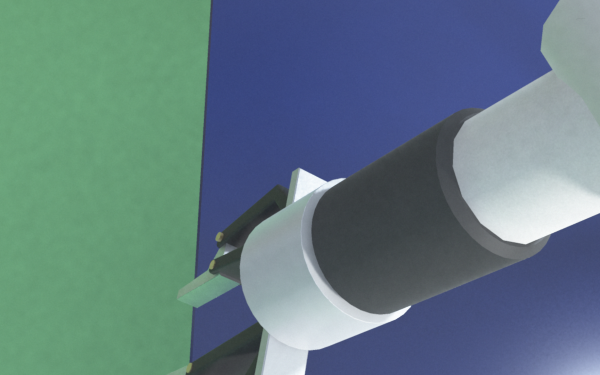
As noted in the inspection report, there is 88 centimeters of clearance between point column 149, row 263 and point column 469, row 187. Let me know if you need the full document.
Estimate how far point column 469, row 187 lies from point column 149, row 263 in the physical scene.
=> 88 centimeters.
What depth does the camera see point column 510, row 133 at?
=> Around 22.6 centimeters.
